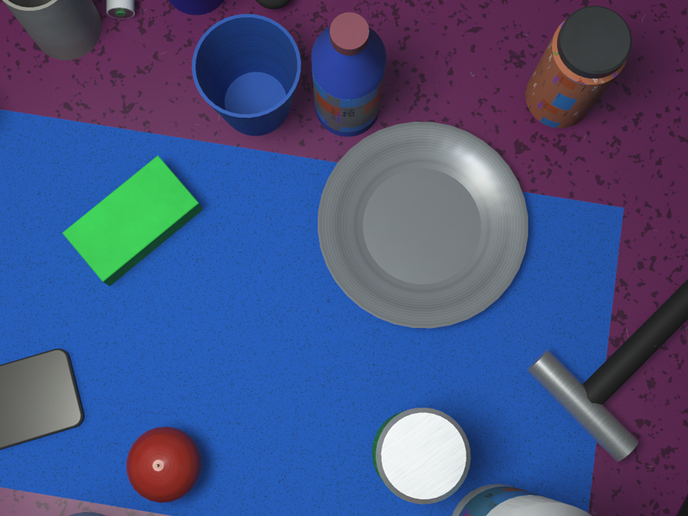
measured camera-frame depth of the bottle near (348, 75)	80 cm
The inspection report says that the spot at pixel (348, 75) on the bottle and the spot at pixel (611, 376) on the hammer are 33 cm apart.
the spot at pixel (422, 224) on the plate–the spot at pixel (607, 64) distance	21 cm
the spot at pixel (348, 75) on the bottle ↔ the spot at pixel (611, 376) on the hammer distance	33 cm
